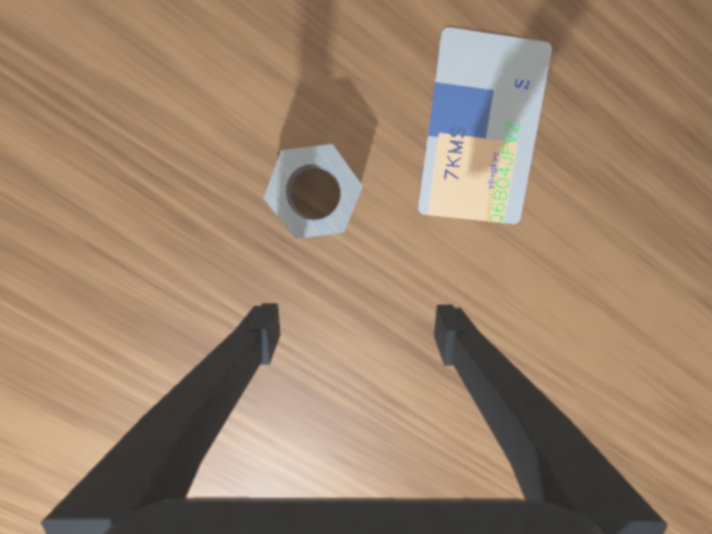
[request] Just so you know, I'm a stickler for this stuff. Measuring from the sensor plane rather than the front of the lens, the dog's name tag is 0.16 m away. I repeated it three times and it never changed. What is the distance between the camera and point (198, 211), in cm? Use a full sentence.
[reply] The scene depth at point (198, 211) is 18.7 cm.
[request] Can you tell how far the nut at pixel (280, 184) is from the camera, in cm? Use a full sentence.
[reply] The nut at pixel (280, 184) is at a depth of 16.7 cm.
